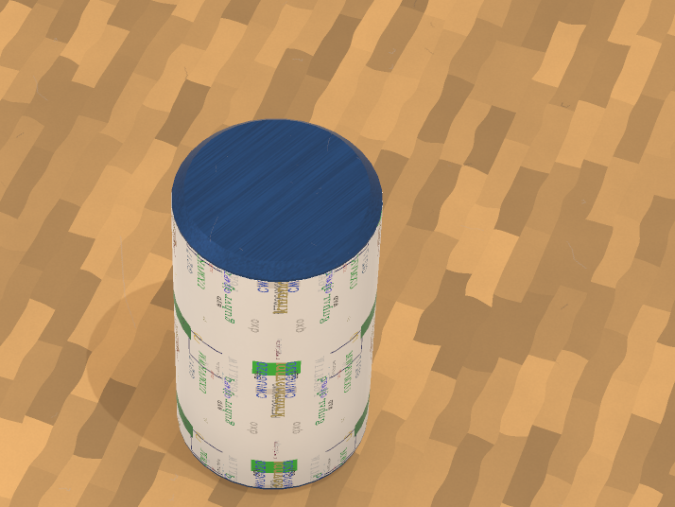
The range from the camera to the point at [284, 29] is 102 cm.
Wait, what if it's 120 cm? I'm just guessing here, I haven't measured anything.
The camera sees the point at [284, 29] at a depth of 102 cm.
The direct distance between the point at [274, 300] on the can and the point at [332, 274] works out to 2 cm.
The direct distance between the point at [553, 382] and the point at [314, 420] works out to 11 cm.
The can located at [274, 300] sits 79 cm from the camera.
